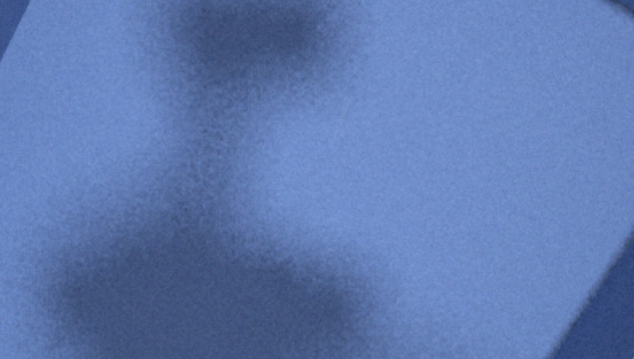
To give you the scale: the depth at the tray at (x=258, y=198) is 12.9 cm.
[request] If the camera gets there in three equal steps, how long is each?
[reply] It works out to 4.3 cm.
